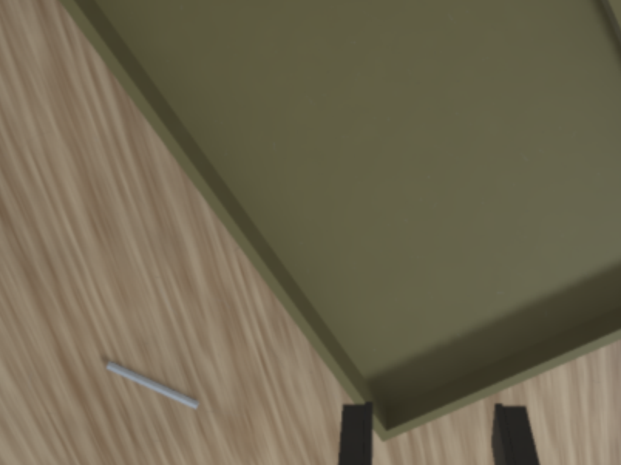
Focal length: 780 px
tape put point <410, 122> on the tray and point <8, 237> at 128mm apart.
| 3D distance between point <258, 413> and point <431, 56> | 134mm |
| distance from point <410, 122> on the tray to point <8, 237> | 128mm |
